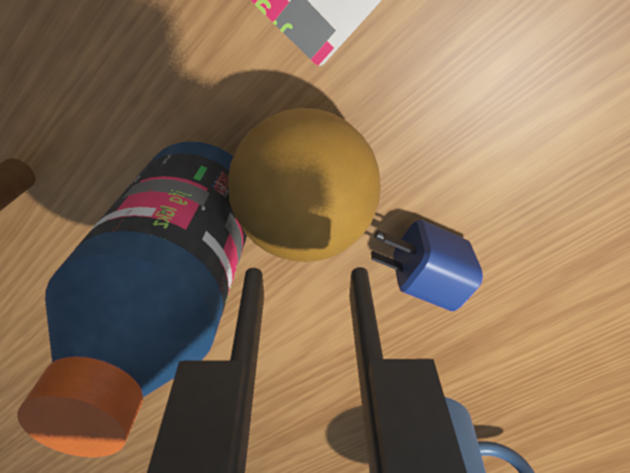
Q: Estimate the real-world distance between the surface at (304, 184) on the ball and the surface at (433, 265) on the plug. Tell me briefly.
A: Somewhere around 3.3 inches.
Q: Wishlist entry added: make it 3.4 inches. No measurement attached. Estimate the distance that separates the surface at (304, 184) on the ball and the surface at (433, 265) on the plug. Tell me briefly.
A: The distance is about 3.3 inches.
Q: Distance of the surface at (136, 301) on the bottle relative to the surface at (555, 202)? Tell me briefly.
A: It comes to 8.2 inches.
